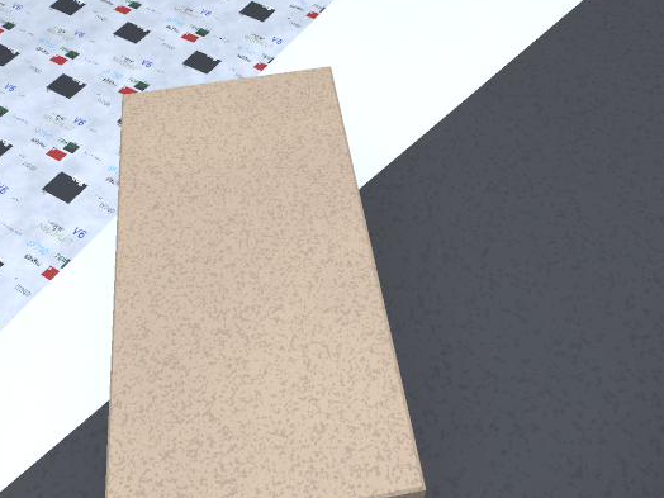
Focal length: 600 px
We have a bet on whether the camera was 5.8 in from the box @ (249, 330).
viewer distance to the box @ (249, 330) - 5.7 in
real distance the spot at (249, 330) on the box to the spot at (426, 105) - 5.4 in
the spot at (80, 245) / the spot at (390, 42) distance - 36.8 in
